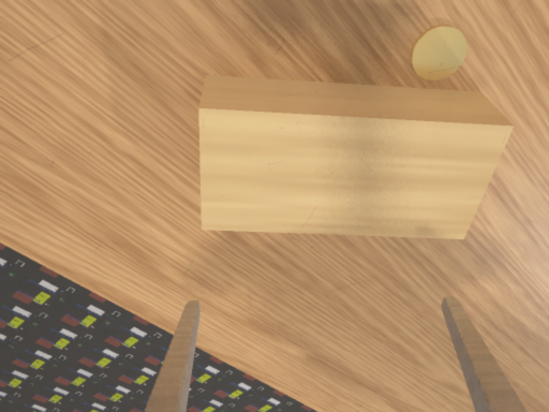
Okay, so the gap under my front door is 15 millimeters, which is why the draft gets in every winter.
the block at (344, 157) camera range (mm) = 149
